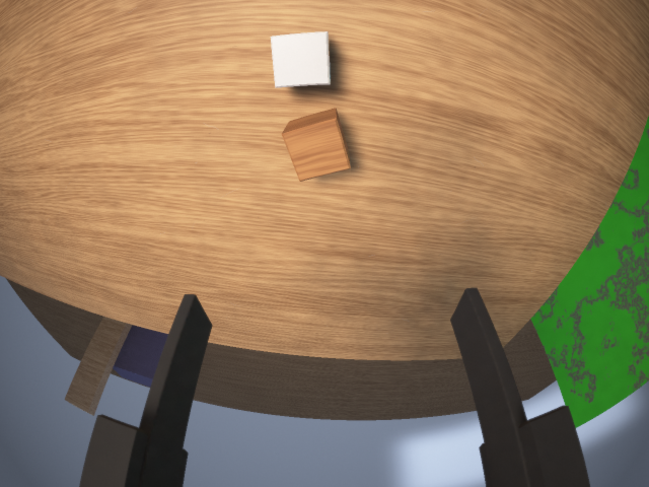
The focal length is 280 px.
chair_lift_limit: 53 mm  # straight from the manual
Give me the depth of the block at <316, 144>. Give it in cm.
17.4
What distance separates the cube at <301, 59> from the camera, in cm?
14.1
